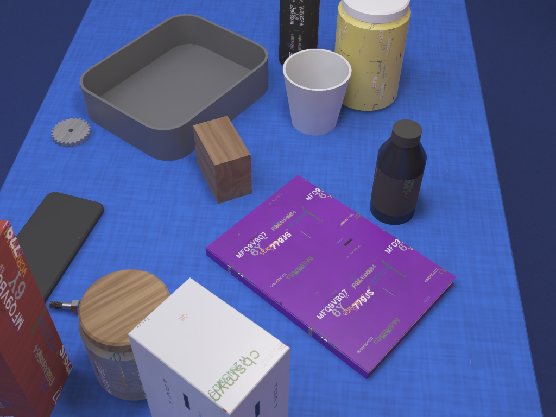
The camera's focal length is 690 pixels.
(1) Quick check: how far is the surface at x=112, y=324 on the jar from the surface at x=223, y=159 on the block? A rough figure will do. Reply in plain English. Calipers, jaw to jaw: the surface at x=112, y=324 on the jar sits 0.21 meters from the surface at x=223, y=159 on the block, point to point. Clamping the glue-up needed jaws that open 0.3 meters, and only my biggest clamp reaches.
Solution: Straight line: 0.21 meters.
